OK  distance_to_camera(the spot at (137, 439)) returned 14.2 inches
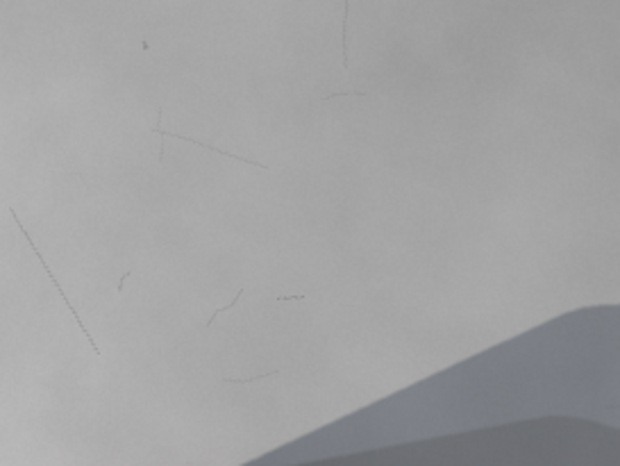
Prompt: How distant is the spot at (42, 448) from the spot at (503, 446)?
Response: ~5.3 inches

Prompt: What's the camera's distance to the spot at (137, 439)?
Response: 14.2 inches

